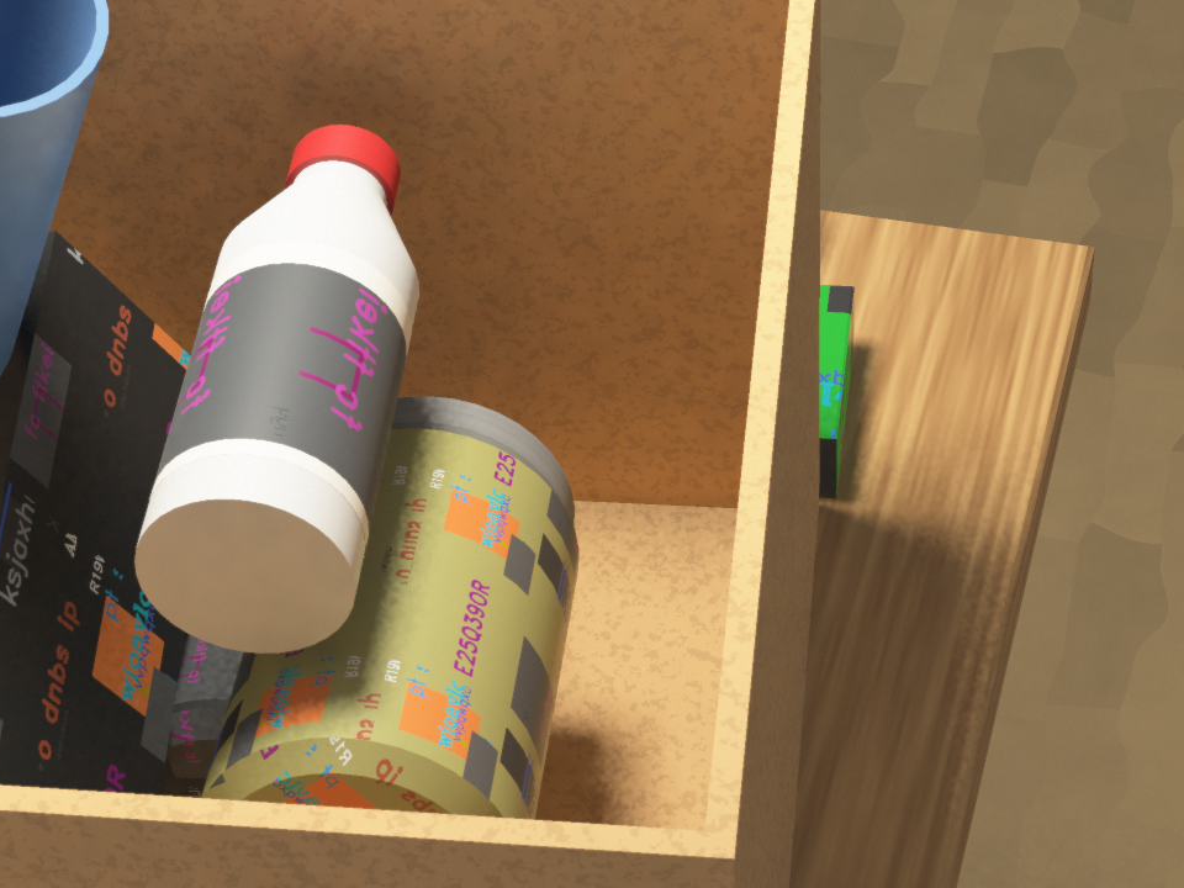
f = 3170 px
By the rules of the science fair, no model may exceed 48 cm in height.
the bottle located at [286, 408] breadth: 5 cm
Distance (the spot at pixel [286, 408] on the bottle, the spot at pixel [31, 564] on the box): 10 cm
